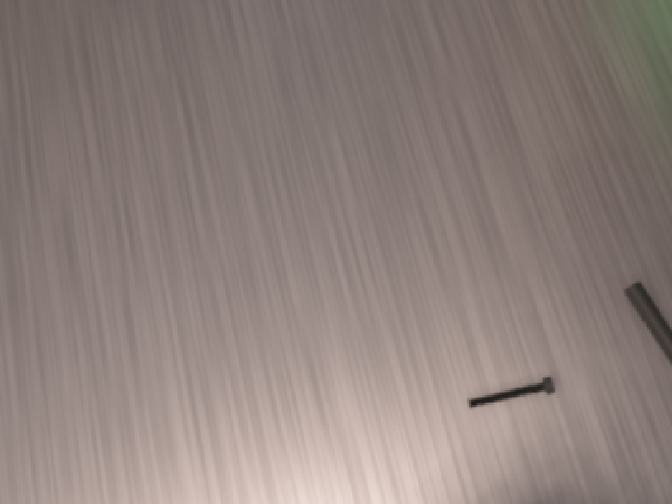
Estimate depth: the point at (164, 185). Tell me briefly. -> Along the camera's viewing axis, the point at (164, 185) is 10.3 in out.
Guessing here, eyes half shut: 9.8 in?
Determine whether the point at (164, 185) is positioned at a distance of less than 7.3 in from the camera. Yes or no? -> No.
